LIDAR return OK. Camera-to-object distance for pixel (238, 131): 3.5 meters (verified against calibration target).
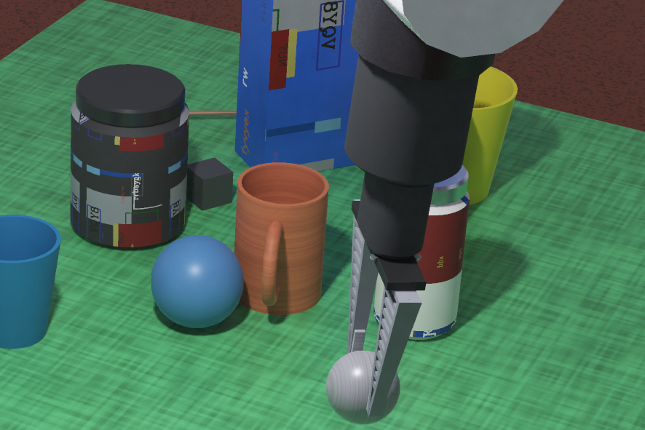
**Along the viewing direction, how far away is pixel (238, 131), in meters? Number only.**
3.5

